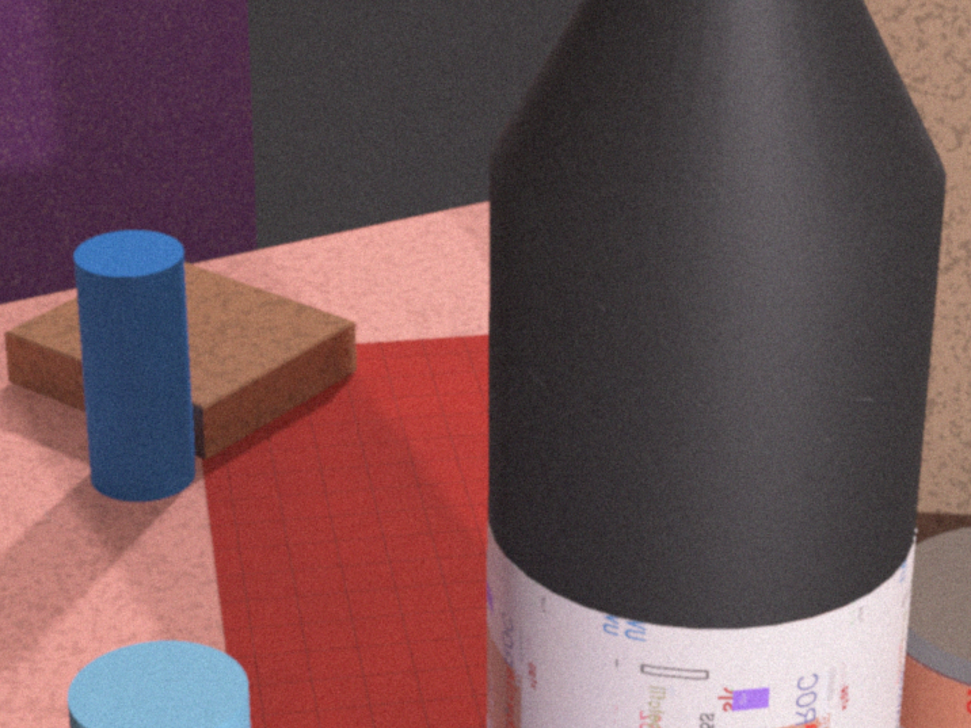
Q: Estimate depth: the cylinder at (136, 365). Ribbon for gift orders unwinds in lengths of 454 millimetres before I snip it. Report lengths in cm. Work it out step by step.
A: Physical span ≈ 8.6 cm
Opposite edges: (127, 230), (142, 501)
Apparent span = √((142 - 127)² + (501 - 230)²) = 271 px
Focal length ≈ 2680 px
Depth = focal length × physical span / apparent span = 2680 × 8.6 / 271 = 85.0 cm
